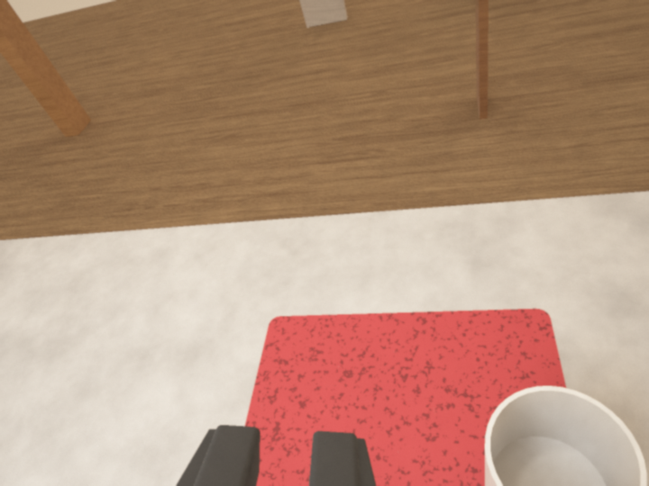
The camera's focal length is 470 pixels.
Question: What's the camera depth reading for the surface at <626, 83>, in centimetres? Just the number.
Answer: 185.8

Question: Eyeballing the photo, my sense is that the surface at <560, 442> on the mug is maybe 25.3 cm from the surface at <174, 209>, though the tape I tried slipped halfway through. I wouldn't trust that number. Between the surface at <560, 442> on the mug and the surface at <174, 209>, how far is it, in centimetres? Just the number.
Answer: 189.7

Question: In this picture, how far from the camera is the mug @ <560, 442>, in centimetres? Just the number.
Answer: 35.7

